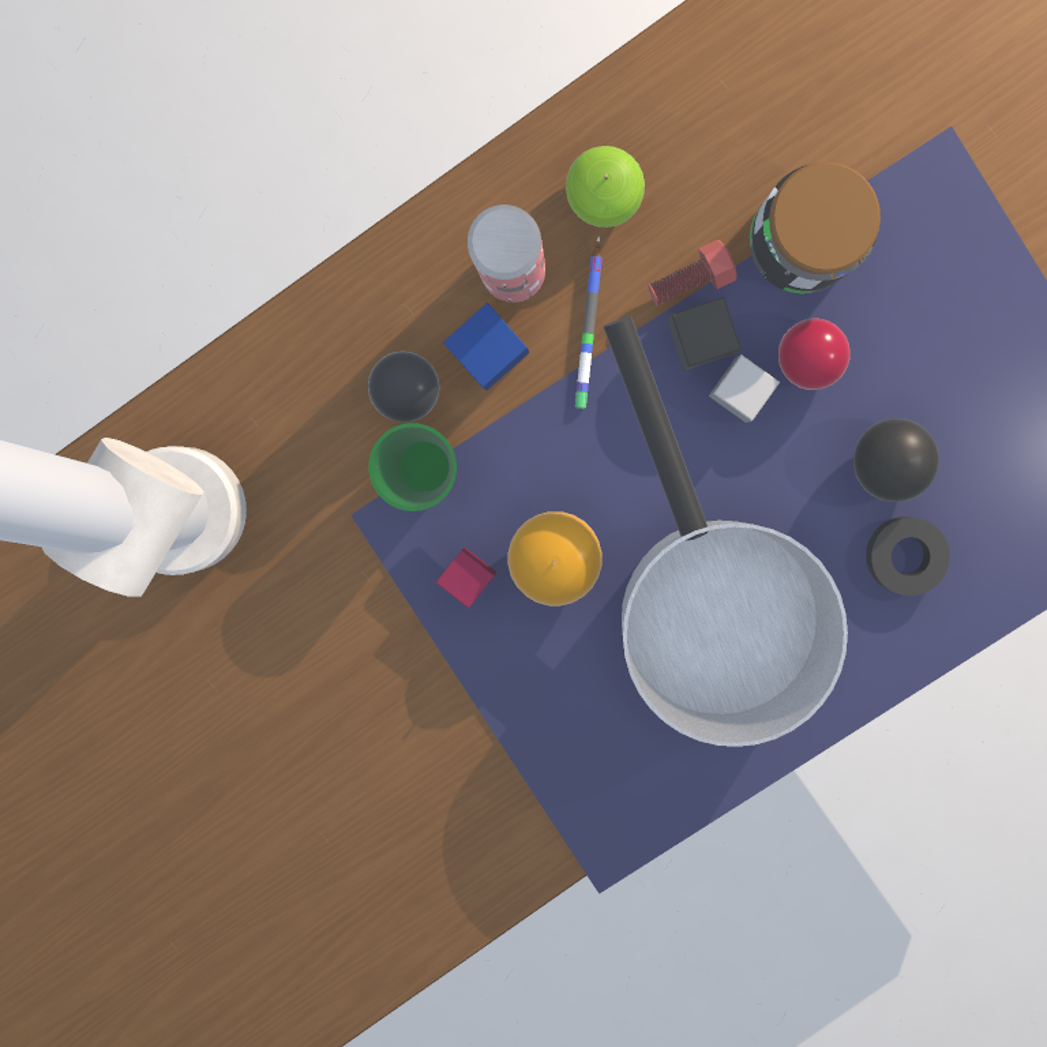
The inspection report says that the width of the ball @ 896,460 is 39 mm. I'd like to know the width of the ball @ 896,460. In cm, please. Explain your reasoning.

Physical span = 3.9 cm, as given
So the width is 3.9 cm.
